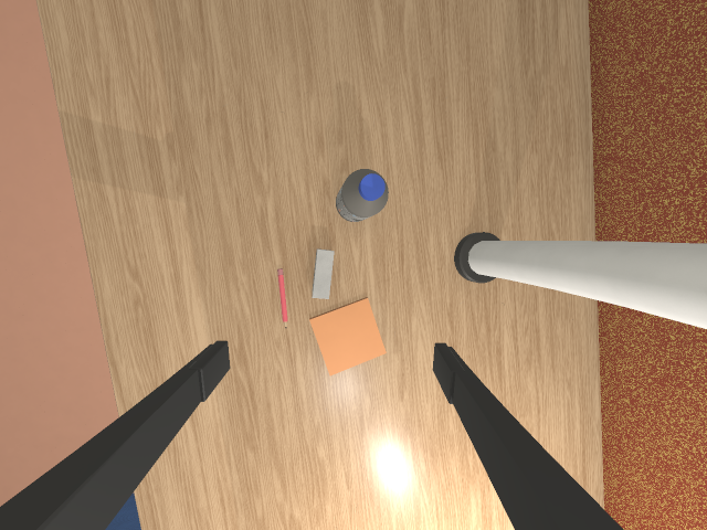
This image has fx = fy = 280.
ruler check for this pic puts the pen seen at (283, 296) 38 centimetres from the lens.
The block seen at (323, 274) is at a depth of 35.9 centimetres.
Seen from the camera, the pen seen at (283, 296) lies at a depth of 38 centimetres.
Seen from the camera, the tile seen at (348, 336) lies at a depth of 39.8 centimetres.
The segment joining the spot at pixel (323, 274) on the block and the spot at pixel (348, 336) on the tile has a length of 10.4 centimetres.
